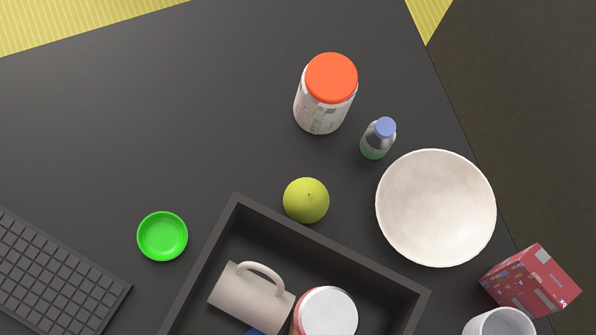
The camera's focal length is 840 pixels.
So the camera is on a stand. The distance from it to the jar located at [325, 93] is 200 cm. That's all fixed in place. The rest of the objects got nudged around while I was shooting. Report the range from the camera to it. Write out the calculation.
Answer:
Depth = 200.0 cm (as stated)
No estimate is needed, so the answer is 200.0 cm.
